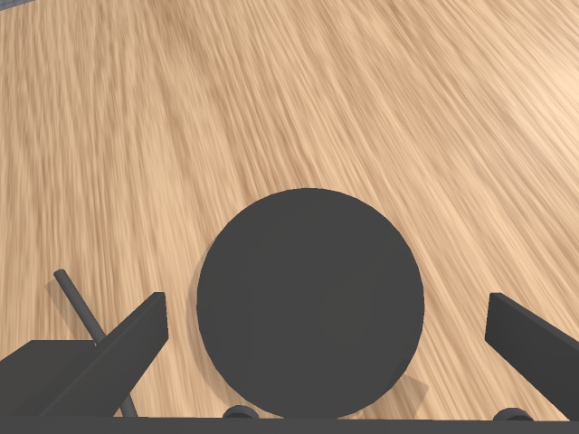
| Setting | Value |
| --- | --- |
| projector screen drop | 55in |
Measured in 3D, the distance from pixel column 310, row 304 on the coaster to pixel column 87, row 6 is 10.1in.
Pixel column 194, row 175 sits 6.1in from the camera.
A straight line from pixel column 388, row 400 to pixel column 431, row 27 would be 7.7in long.
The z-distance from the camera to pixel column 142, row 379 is 4.8in.
